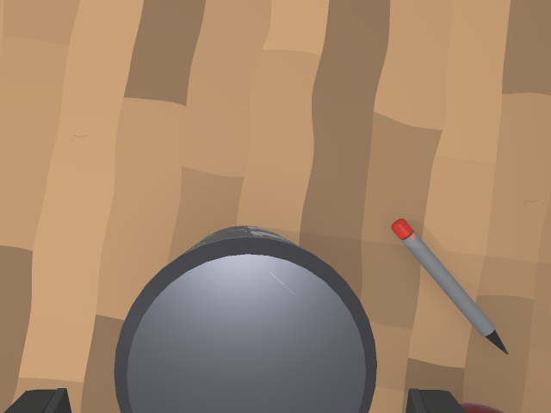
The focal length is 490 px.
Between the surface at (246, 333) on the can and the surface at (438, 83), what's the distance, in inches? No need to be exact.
approx. 7 inches
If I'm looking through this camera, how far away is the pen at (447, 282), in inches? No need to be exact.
approx. 9 inches
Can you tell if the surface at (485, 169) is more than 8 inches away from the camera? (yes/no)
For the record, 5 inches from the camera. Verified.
no
